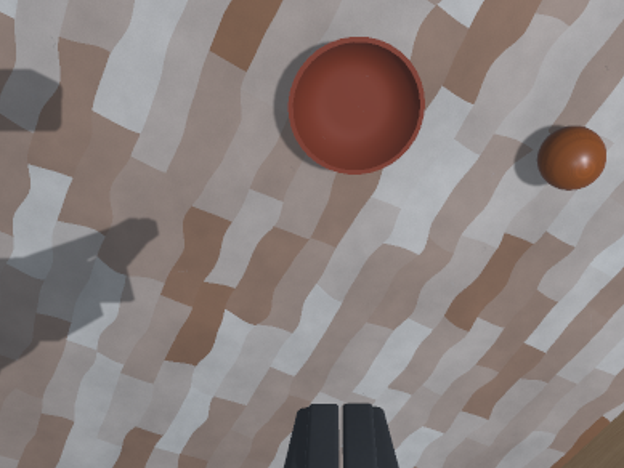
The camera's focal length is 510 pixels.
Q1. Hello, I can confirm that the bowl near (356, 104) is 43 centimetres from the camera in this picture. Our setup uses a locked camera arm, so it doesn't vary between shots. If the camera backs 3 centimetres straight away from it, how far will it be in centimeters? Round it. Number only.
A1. 46

